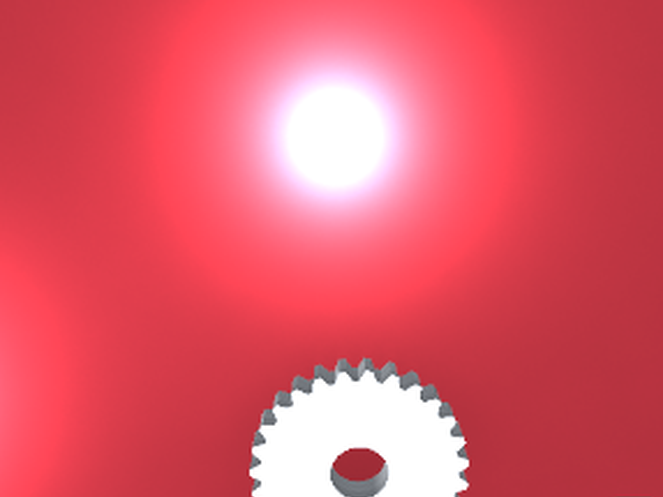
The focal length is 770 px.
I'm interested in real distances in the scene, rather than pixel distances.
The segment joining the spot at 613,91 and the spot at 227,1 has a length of 73 mm.
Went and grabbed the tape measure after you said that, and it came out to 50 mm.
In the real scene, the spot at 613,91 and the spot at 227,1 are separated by 50 mm, point to point.
